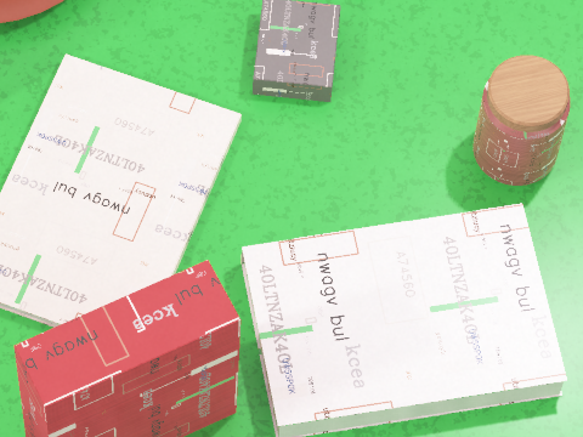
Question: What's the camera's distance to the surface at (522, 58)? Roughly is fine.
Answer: 2.4 m

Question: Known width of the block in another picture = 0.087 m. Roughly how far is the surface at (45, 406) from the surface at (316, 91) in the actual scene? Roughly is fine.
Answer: 0.5 m

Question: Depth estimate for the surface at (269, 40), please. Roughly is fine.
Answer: 2.5 m

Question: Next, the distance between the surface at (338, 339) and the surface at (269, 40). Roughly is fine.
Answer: 0.3 m

